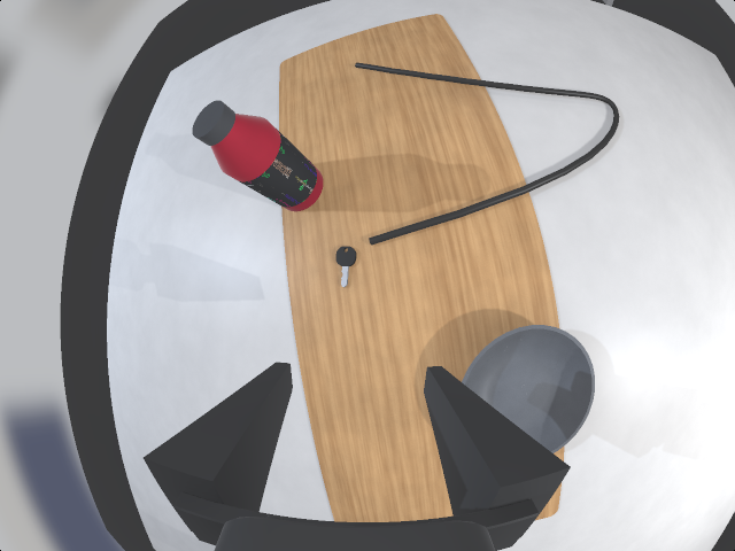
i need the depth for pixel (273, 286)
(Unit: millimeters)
277 mm
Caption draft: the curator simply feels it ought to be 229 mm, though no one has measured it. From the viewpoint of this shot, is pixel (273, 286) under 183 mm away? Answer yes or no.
no
